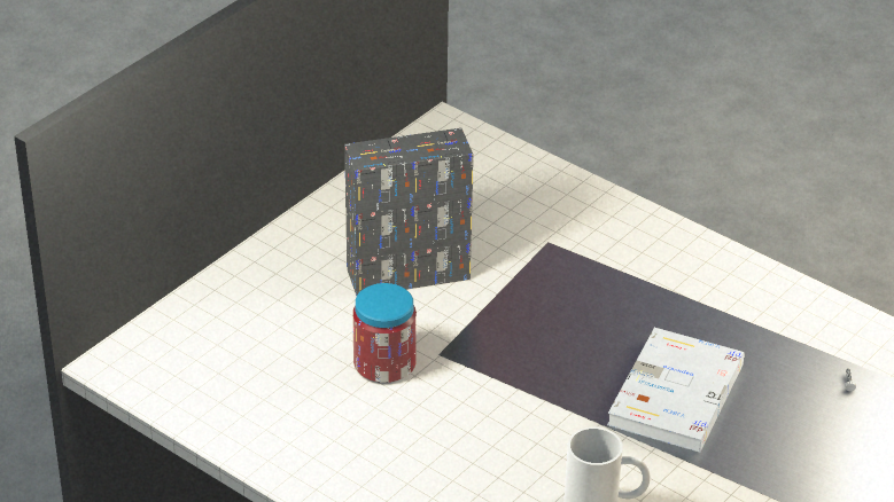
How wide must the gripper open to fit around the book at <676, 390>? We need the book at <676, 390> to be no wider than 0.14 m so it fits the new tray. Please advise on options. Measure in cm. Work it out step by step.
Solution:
Distance from the camera ≈ 296.9 cm
Edge pixels: (632, 368), (720, 410)
Apparent size = √((720 − 632)² + (410 − 368)²) = 98 px
Focal length ≈ 2300 px
Real size = distance from the camera × apparent size / focal length = 296.9 × 98 / 2300 = 12.7 cm
